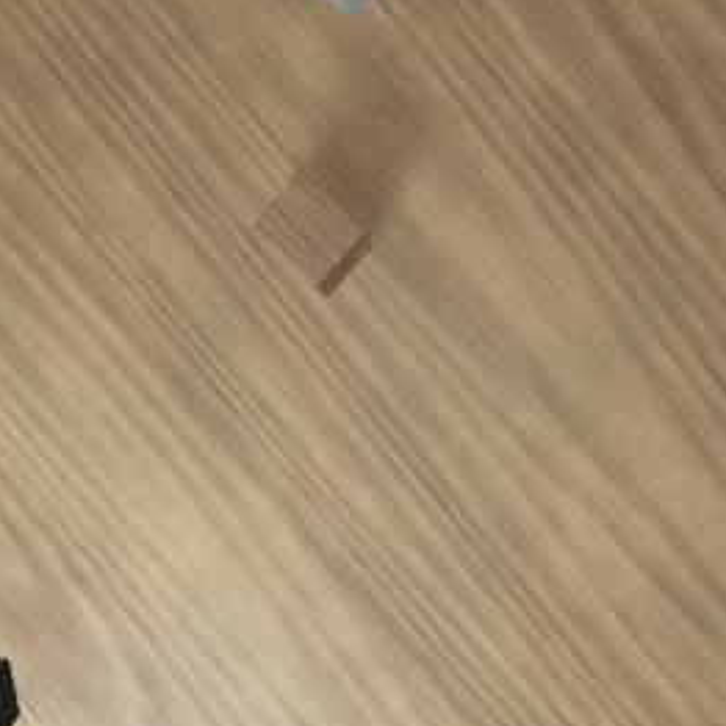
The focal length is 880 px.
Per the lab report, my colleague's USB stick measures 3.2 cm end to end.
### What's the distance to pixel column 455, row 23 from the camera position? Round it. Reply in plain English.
43 cm from the camera.

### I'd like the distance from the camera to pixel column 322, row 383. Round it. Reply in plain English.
It's roughly 42 cm from the lens.

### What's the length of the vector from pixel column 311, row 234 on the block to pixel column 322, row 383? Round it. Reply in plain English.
About 7 cm, straight-line.

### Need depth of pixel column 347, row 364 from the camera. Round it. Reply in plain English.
Its depth is about 42 cm.

